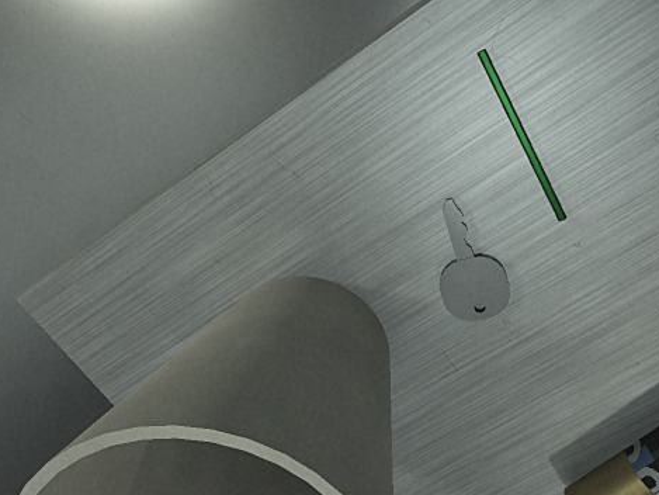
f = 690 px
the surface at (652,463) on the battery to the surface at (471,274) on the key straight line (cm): 9
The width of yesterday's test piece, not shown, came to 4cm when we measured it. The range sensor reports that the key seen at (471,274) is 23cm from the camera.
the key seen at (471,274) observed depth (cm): 23
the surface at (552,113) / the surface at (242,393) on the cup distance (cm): 13
